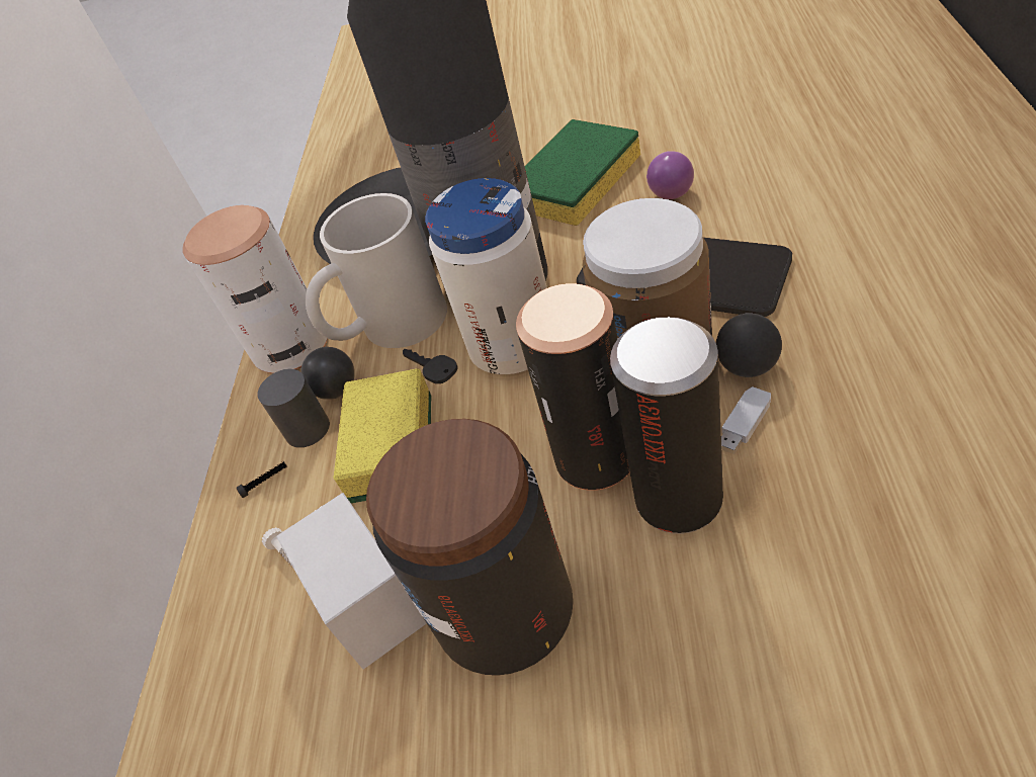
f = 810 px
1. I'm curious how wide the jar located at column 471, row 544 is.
7.7 centimetres
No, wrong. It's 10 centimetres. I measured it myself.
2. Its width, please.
10 centimetres
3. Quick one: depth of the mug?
76.4 centimetres
